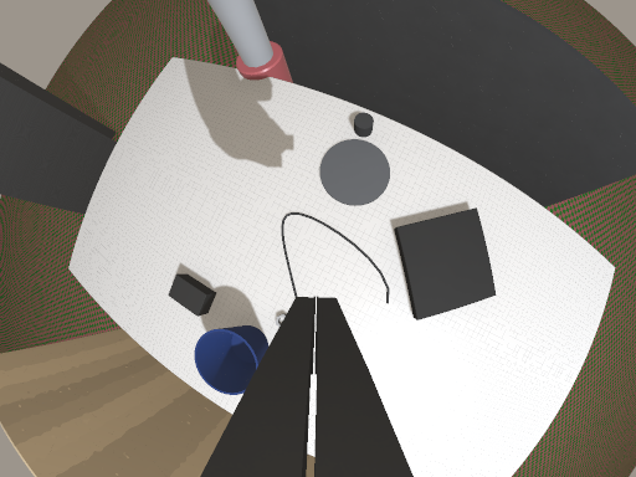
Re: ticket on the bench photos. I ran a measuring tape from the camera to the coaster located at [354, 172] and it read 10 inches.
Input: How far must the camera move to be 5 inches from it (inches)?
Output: 5
